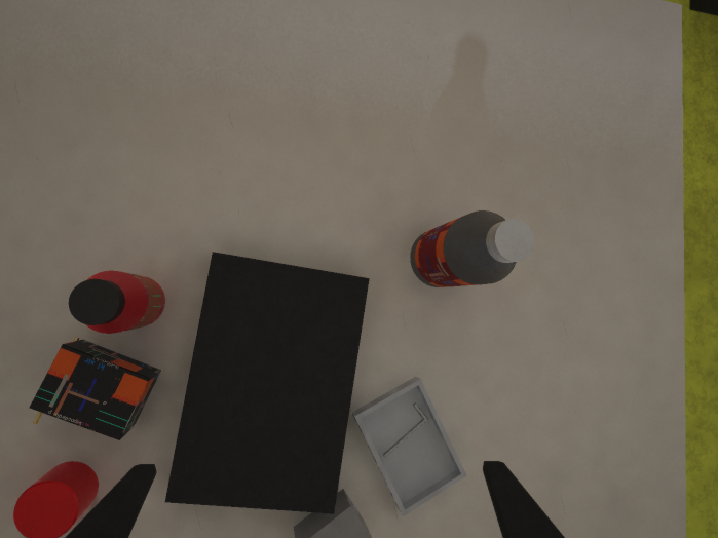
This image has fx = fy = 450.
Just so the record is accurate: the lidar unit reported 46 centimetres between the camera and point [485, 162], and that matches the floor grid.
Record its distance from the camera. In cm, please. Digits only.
46
